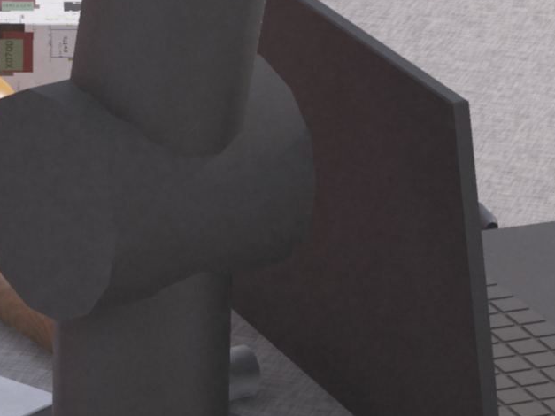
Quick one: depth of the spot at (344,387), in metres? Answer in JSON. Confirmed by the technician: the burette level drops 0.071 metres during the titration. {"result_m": 2.01}
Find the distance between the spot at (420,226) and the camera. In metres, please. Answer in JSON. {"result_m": 1.85}
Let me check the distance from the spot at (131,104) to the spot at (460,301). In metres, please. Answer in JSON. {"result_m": 0.19}
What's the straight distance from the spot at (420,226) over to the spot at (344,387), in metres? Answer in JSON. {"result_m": 0.18}
